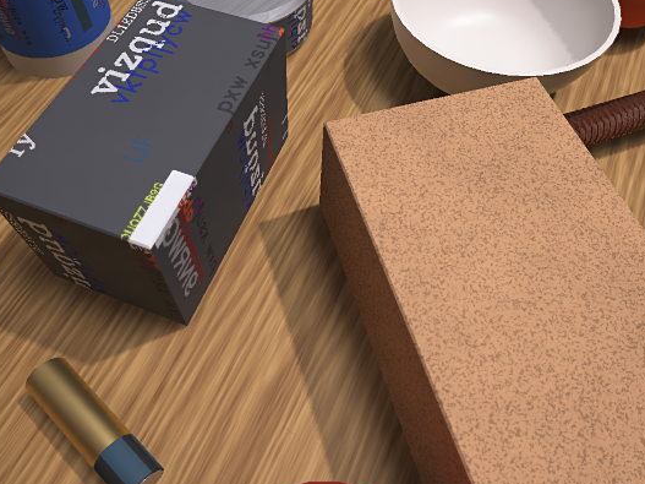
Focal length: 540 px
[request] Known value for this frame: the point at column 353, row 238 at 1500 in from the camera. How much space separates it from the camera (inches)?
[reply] About 8.9 in, going by the photo. Is 1500 in a typo?
